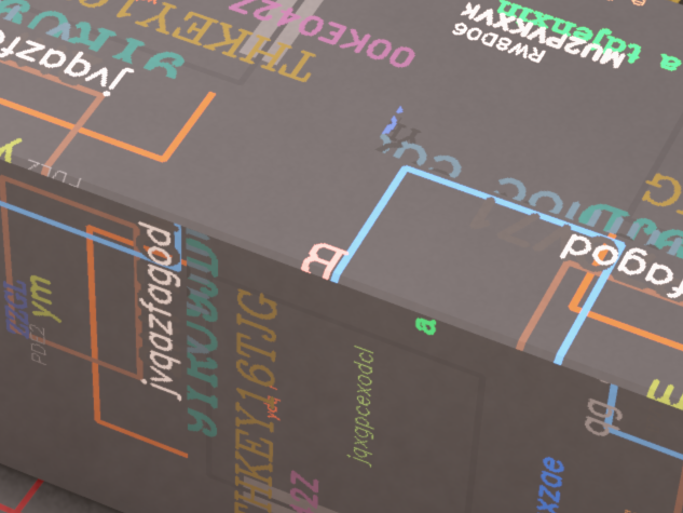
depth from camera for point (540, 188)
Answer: 38.6 cm
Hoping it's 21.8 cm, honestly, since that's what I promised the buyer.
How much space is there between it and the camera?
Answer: 38.6 cm
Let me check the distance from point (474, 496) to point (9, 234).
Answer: 7.4 cm
